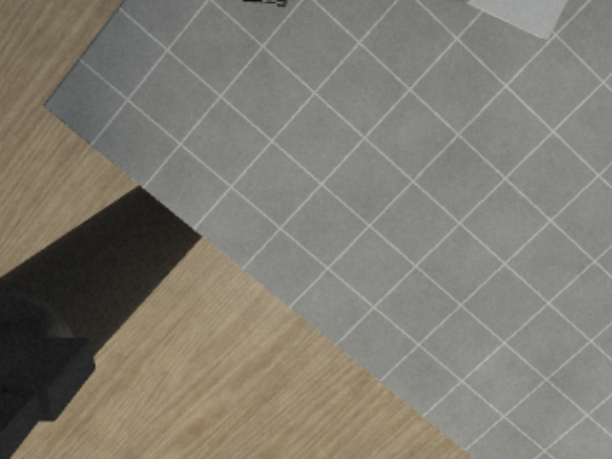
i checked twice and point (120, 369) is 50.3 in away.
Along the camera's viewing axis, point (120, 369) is 50.3 in out.
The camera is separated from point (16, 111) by 44.3 in.
